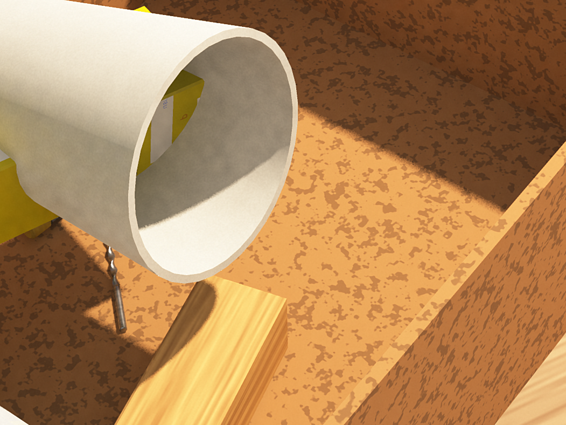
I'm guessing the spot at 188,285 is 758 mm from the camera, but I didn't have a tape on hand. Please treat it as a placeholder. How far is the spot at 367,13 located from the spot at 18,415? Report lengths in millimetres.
Roughly 248 mm.

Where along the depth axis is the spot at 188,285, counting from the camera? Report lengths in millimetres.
Roughly 638 mm.

